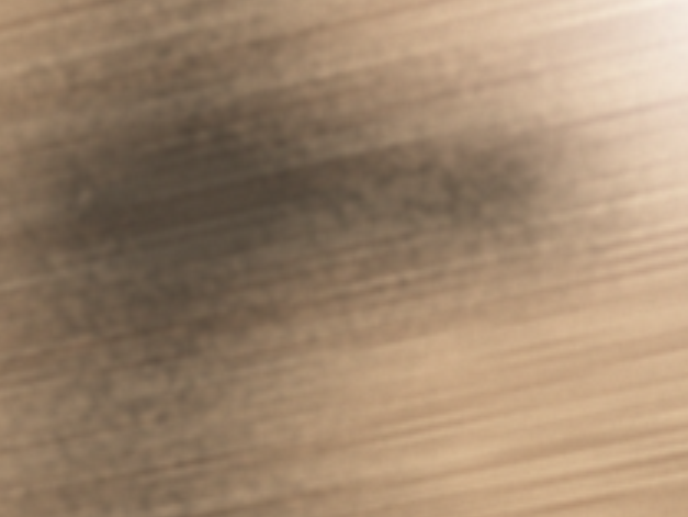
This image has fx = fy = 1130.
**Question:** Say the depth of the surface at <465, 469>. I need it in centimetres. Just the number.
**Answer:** 27.5

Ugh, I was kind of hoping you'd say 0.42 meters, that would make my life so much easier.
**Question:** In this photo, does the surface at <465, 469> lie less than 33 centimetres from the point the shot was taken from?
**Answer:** yes

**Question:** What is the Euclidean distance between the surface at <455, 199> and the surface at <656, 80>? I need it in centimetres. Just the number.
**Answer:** 5.2

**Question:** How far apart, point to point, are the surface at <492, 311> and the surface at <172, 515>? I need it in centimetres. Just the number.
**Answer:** 9.7

